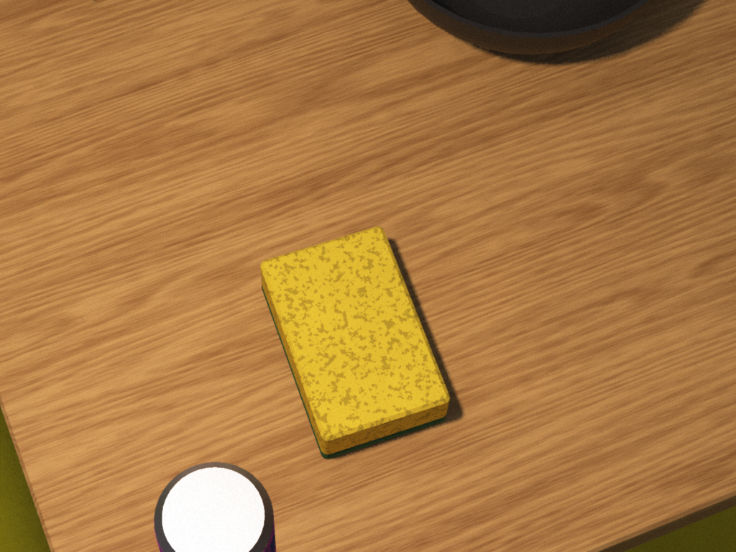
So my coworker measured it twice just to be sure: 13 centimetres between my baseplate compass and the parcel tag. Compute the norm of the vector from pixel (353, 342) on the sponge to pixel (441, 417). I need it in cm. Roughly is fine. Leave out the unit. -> 6
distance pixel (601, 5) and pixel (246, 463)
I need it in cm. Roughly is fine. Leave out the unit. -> 35
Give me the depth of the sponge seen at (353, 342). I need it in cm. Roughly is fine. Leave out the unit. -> 91
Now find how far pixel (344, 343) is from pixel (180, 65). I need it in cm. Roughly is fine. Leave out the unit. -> 22
